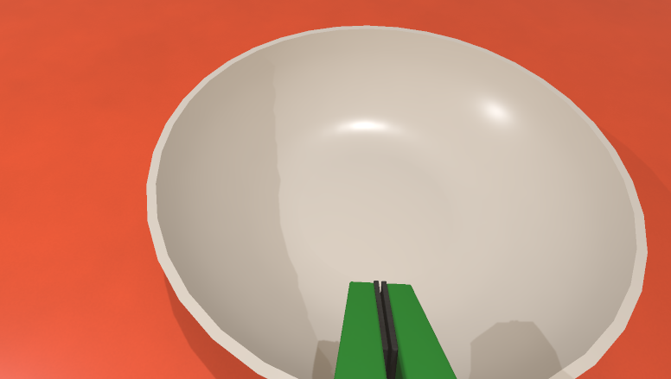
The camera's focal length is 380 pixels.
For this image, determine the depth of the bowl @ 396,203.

0.174 m.

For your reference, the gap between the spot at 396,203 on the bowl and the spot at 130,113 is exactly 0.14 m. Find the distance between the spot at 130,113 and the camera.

0.188 m.

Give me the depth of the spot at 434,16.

0.258 m.

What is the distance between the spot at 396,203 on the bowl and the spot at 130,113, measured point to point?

0.14 m.

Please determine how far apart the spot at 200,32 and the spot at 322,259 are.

0.176 m.

